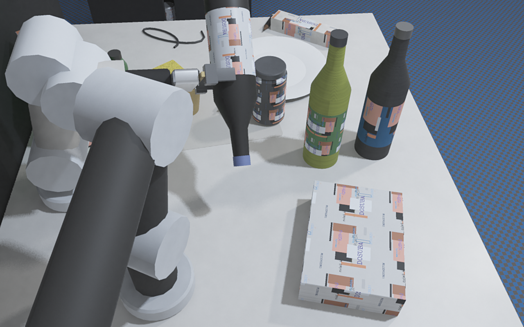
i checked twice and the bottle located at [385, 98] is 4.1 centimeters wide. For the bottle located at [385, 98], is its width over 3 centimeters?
Yes
